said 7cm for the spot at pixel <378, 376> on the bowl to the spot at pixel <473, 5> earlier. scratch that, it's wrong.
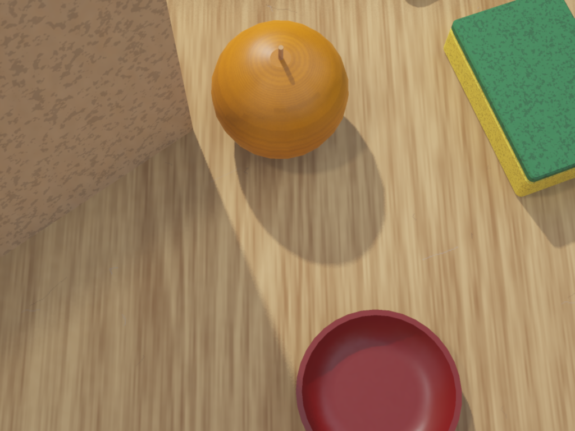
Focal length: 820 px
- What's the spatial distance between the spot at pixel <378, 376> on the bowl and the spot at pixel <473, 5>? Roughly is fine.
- Roughly 24cm in a straight line.
